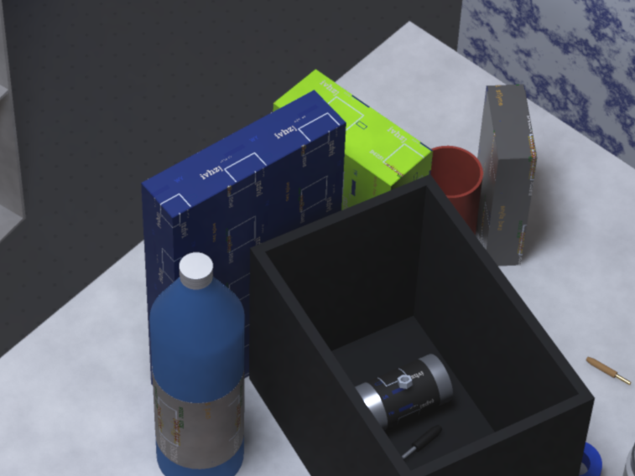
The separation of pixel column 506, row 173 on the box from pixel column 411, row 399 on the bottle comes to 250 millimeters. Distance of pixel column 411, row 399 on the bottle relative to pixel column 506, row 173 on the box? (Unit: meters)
0.25 m
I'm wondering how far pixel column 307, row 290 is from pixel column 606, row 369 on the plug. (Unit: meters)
roughly 0.33 m
